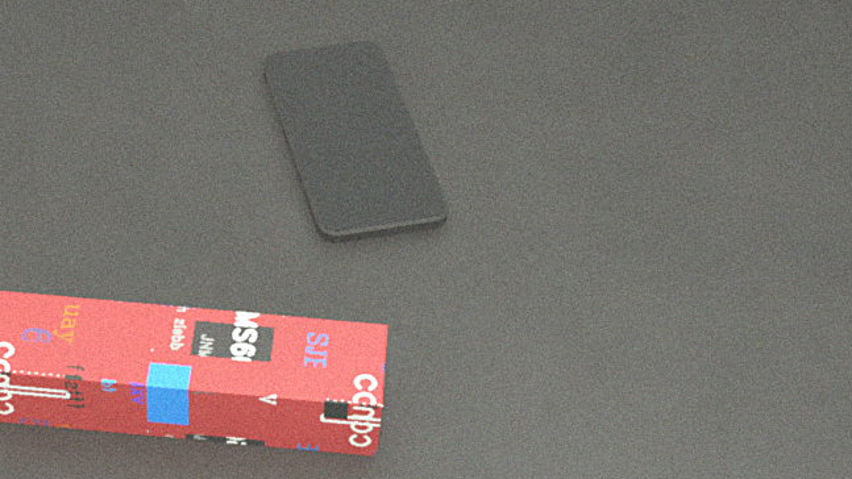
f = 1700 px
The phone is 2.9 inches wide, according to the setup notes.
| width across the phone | 2.9 inches |
